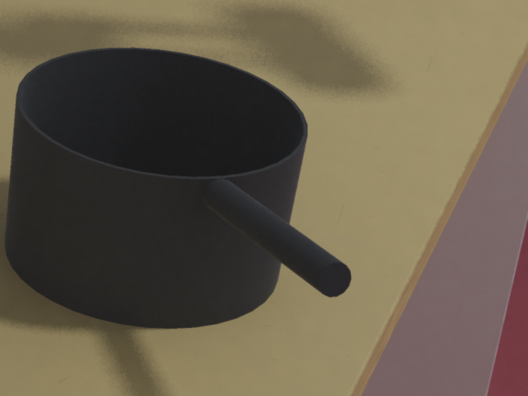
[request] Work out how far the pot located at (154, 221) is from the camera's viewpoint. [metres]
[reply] ~1.49 meters
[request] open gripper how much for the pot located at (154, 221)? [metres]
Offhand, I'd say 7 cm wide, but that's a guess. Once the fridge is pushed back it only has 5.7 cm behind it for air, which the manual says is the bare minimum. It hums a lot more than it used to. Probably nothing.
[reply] ~0.19 meters
